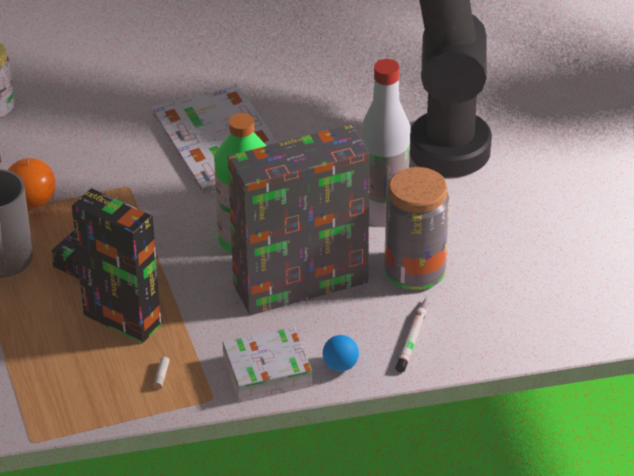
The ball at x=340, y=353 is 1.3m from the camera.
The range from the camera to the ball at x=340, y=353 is 1.3m.
